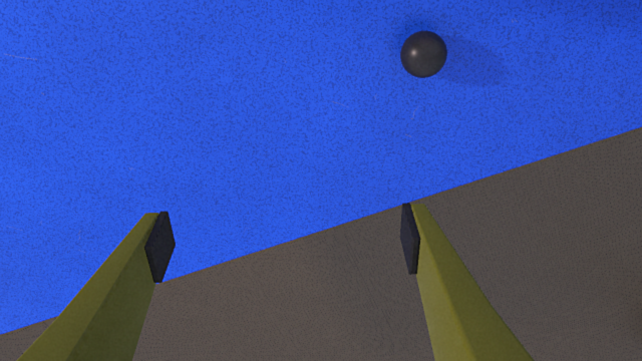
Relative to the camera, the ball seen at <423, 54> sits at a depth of 26.6 centimetres.
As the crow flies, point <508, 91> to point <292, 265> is 122.3 centimetres.
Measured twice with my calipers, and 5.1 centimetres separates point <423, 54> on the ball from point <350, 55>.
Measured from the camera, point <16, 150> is 36.1 centimetres away.
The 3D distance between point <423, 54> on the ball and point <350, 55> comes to 5.1 centimetres.
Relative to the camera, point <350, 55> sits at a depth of 32.1 centimetres.
